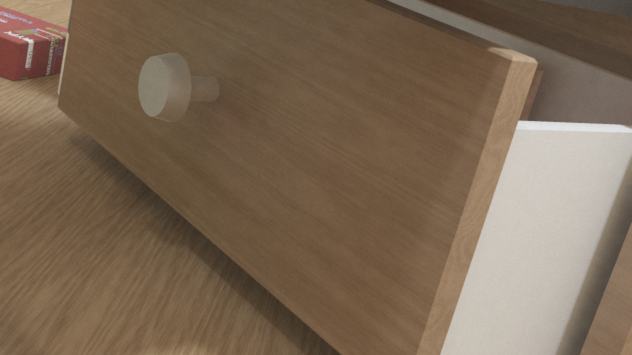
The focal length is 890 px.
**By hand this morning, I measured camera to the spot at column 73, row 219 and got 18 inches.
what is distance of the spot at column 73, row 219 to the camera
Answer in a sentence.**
The depth of the spot at column 73, row 219 is 18 inches.

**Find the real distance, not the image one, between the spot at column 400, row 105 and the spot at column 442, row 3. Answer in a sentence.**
Measured in 3D, the distance from the spot at column 400, row 105 to the spot at column 442, row 3 is 16.7 inches.

